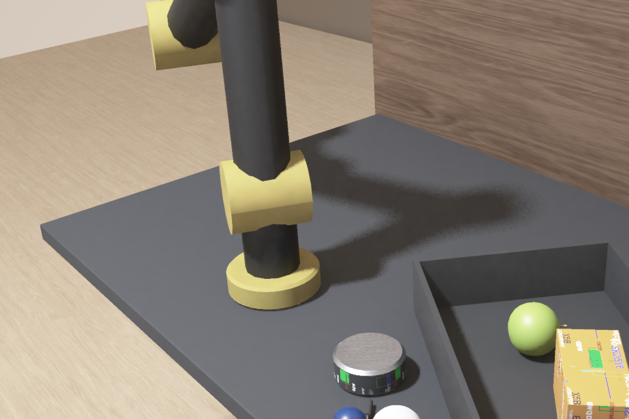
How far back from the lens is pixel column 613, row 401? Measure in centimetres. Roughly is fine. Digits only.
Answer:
89
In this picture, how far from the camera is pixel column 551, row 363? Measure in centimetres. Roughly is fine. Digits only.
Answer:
109
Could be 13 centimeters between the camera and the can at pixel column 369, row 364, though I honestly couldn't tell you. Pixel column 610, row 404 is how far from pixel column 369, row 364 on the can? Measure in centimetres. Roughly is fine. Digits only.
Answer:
28
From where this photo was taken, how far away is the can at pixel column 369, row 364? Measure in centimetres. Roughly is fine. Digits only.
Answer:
105
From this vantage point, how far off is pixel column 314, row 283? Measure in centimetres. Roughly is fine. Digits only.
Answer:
125
